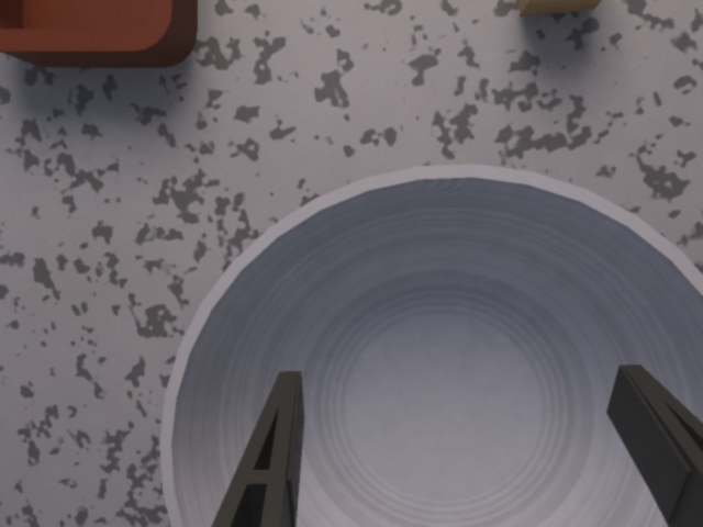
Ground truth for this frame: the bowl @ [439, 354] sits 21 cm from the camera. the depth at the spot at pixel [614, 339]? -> ~18.8 cm
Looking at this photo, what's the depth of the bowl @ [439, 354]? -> 21 cm
